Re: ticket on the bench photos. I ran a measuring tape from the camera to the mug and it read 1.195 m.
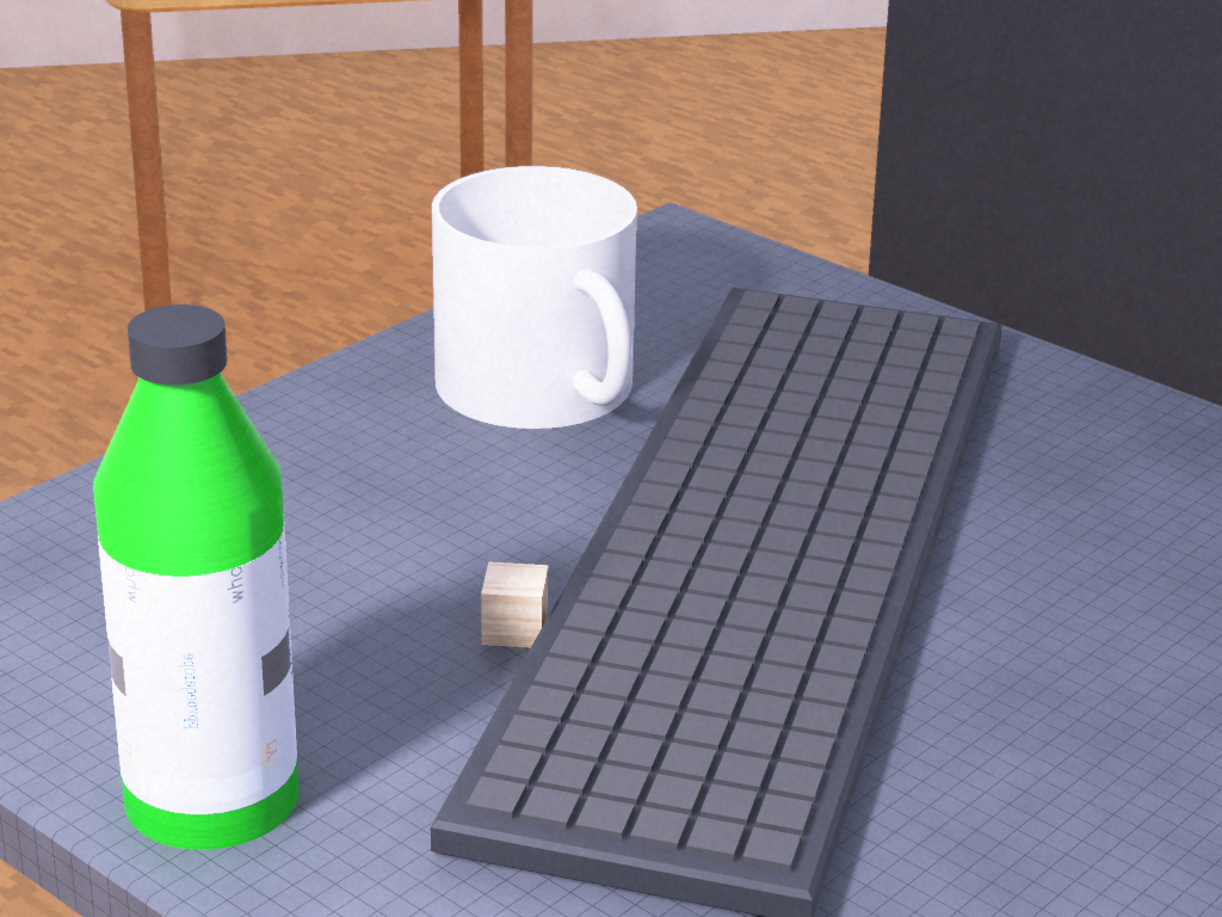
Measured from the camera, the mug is 1.195 m away.
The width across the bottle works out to 0.065 m.
